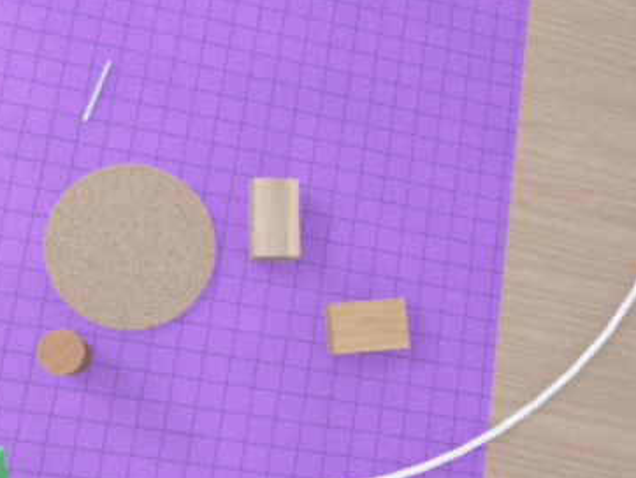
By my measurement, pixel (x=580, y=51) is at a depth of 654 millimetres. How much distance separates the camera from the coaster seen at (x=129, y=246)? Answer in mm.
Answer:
~536 millimetres
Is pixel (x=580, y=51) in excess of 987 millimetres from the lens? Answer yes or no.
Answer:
no
